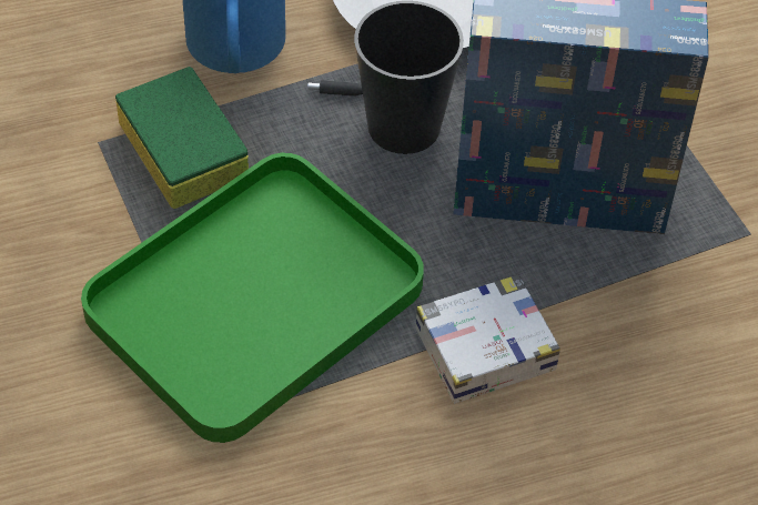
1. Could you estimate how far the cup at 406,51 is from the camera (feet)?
4.7 feet.
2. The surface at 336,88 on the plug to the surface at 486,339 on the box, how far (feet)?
1 foot.
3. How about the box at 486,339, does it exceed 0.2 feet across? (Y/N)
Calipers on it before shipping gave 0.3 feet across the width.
Y.
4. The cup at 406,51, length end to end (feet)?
0.4 feet.
